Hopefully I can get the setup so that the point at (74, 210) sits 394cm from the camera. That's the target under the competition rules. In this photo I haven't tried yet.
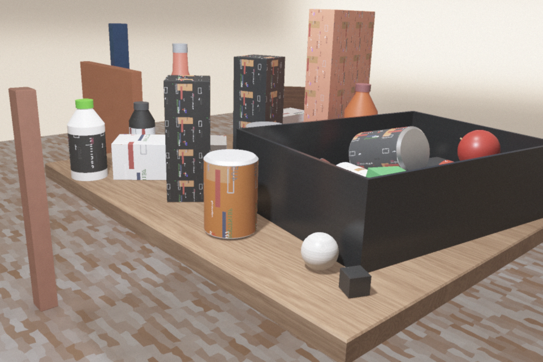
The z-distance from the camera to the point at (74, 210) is 322cm.
